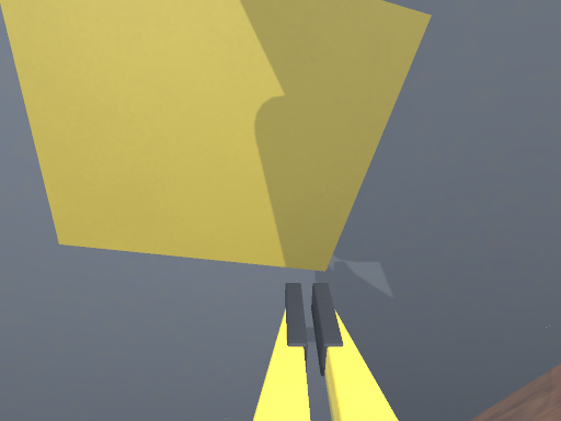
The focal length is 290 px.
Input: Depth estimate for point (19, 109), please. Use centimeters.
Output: Approx. 10.5 cm
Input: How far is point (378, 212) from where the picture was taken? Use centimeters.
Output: Approx. 14.4 cm
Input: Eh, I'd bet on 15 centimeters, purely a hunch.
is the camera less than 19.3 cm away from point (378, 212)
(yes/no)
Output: Yes
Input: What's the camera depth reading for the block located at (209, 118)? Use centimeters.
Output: Approx. 5.3 cm
